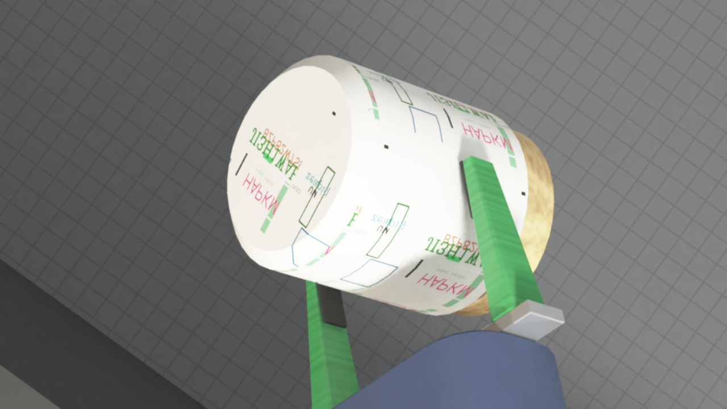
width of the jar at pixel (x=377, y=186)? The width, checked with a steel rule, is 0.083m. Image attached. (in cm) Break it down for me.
Physical size = 8.3 cm (as stated)
No estimate is needed, so the answer is 8.3 cm.
